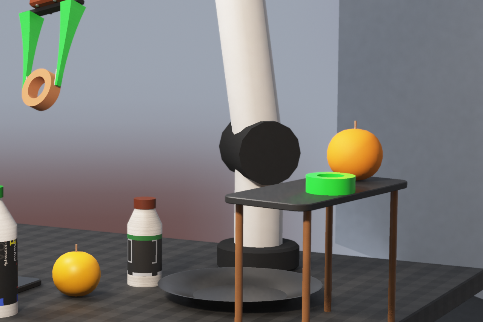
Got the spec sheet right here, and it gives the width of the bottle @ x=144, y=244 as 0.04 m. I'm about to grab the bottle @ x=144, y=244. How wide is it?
0.04 m

